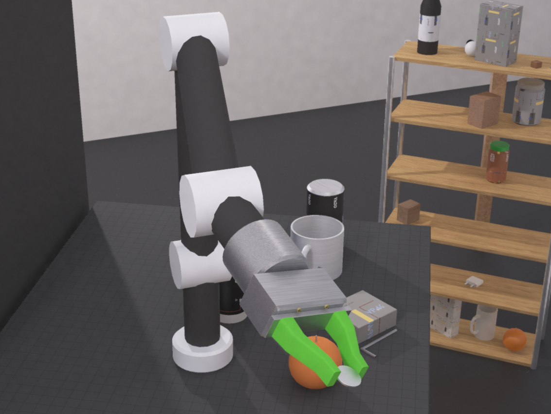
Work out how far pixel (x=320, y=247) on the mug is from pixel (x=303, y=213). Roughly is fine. 241 centimeters
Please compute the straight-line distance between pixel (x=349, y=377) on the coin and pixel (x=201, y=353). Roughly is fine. 53 centimeters
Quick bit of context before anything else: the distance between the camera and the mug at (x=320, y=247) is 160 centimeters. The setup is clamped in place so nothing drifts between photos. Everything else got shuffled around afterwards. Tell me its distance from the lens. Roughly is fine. 160 centimeters
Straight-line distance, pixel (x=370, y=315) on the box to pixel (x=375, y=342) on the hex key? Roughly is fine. 4 centimeters
